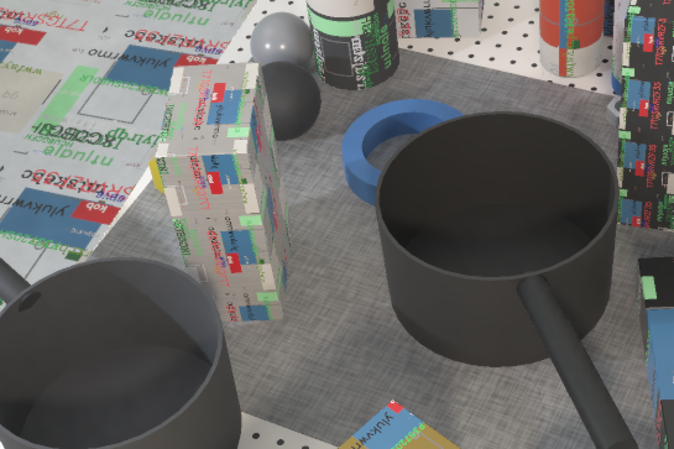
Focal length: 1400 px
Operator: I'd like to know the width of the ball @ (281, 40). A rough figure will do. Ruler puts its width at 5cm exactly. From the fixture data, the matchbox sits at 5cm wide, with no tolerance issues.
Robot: 5cm
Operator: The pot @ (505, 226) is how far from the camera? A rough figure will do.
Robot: 102cm
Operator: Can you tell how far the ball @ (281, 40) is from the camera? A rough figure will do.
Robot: 114cm
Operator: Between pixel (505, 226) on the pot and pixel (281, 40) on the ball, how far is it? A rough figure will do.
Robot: 26cm
